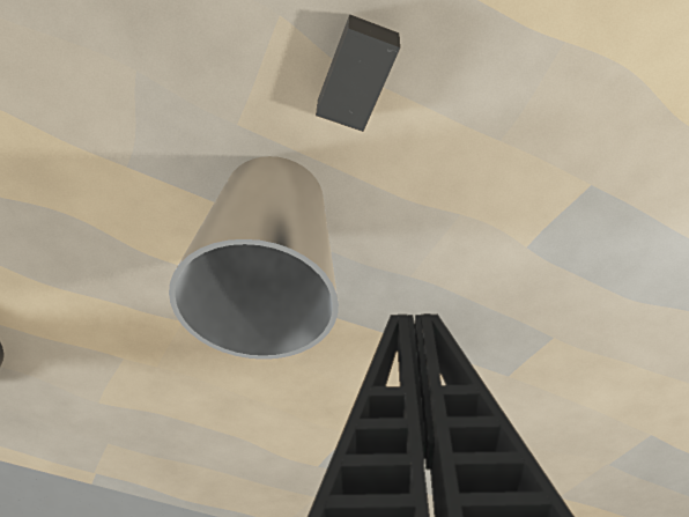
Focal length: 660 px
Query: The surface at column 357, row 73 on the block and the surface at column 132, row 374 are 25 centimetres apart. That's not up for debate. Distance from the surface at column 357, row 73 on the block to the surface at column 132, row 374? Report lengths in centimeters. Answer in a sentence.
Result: Measured in 3D, the distance from the surface at column 357, row 73 on the block to the surface at column 132, row 374 is 25 centimetres.
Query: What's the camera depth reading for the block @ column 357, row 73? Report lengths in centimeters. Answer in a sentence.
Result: The depth of the block @ column 357, row 73 is 26 centimetres.
